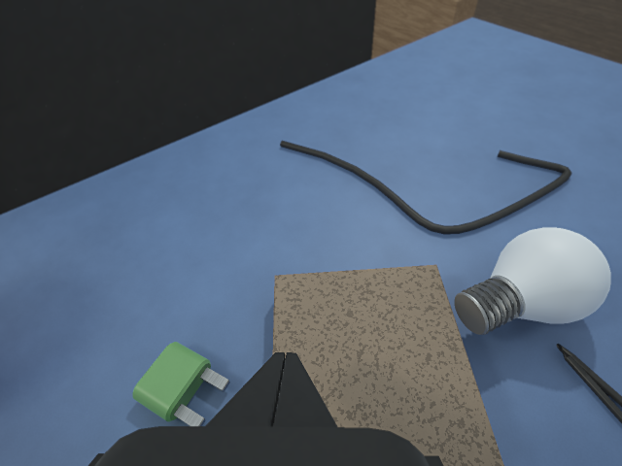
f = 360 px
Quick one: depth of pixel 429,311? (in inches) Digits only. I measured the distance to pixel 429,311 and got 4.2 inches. 4.2
